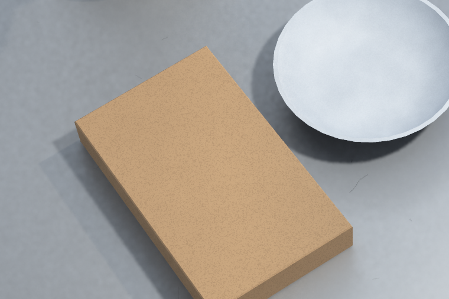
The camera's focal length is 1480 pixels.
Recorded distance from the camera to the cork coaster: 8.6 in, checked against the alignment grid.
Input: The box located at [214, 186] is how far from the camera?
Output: Around 38.5 in.
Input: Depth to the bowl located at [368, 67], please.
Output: Its depth is about 41 in.
